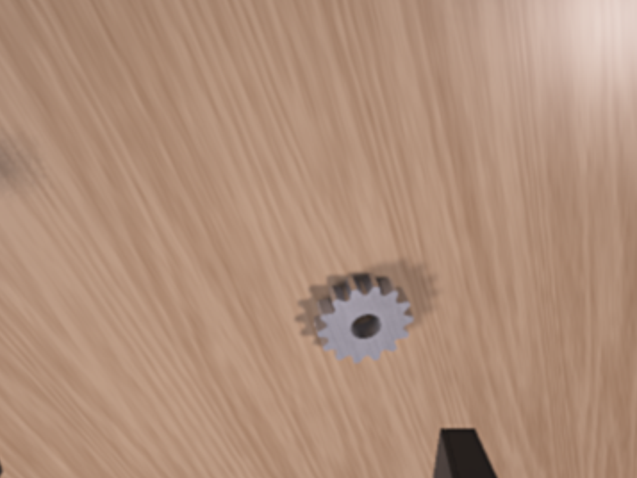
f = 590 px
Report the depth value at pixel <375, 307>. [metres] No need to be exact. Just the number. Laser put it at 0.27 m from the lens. 0.27
